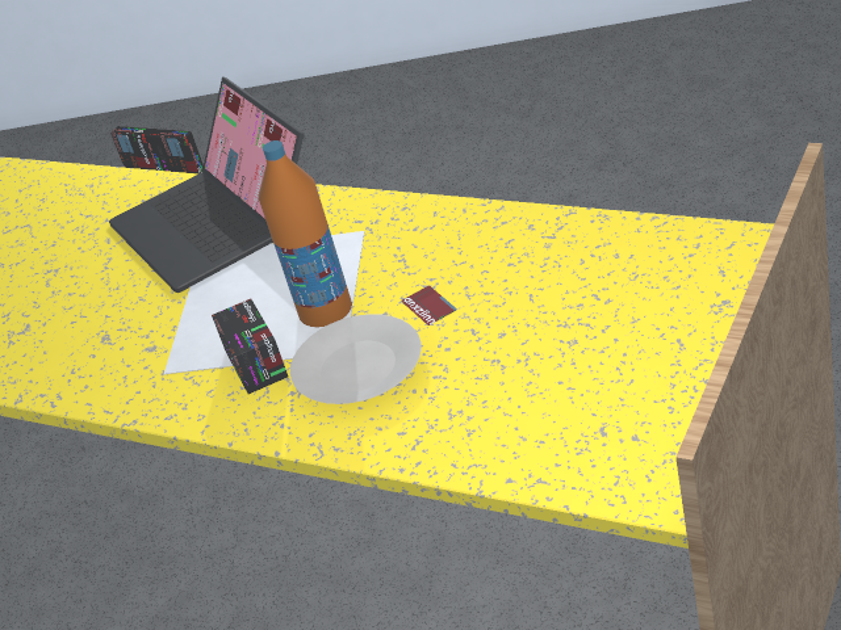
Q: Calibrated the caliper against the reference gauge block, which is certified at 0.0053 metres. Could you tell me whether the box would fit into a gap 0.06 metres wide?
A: No
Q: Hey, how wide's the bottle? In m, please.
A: 0.09
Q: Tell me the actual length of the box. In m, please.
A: 0.14
